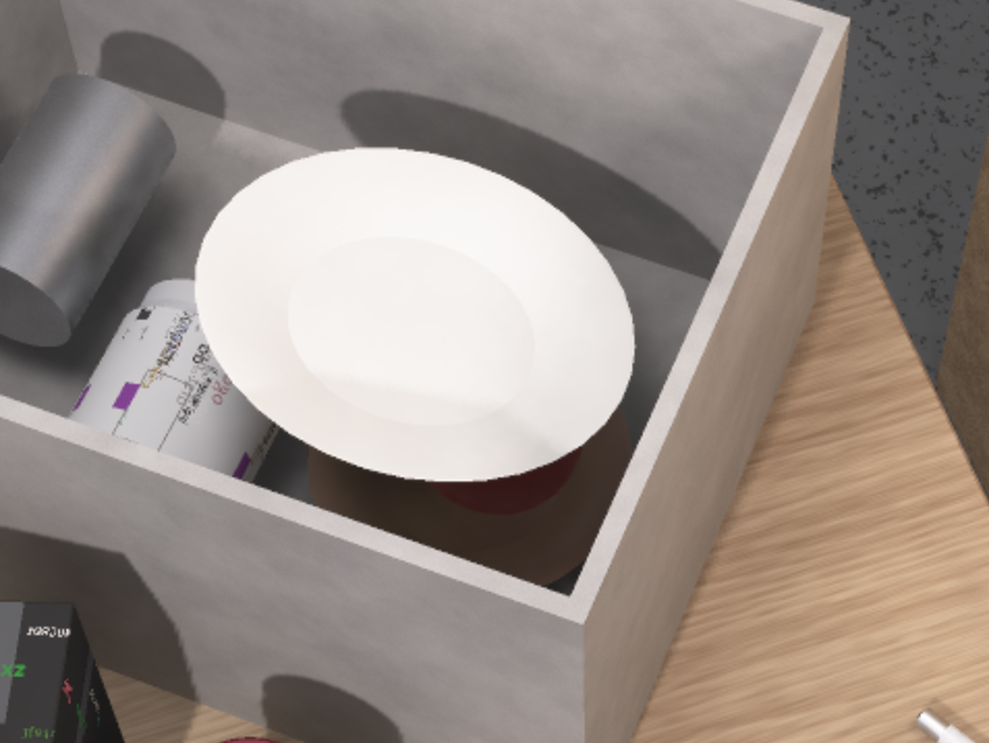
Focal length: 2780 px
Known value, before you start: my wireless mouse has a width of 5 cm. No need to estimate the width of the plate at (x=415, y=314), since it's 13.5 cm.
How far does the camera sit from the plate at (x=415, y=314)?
85.6 cm
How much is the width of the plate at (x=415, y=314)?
13.5 cm
